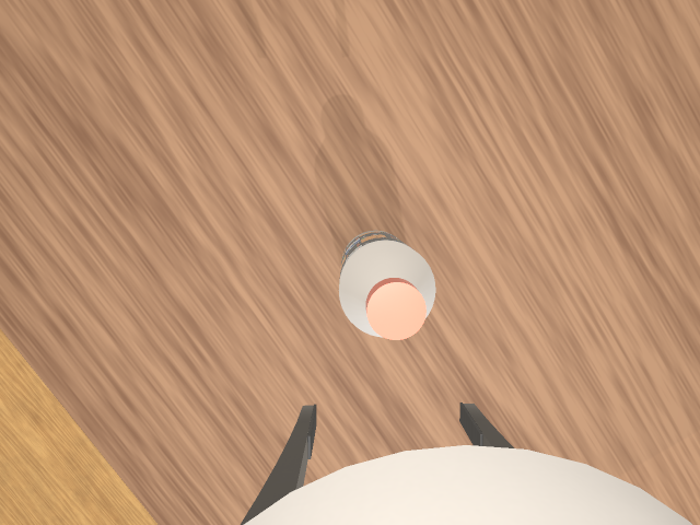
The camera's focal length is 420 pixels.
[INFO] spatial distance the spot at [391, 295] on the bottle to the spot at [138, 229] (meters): 0.264
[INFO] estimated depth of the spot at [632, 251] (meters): 0.374
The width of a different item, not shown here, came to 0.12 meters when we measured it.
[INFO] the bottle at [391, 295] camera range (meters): 0.211
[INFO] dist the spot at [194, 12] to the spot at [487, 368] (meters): 0.397
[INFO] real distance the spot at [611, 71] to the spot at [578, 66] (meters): 0.029
